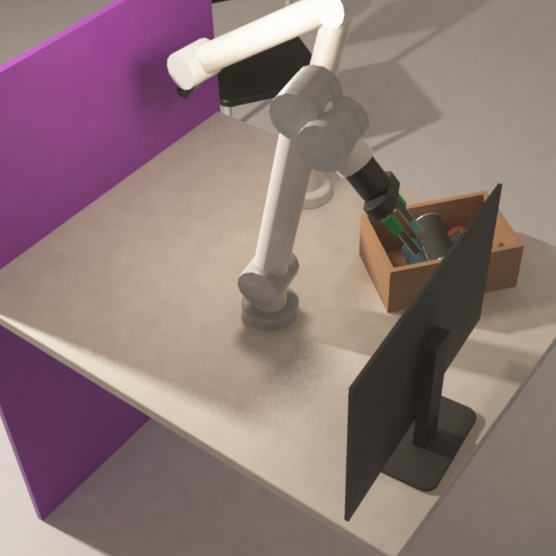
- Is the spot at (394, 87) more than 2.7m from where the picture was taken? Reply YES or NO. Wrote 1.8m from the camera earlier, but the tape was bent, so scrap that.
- YES.
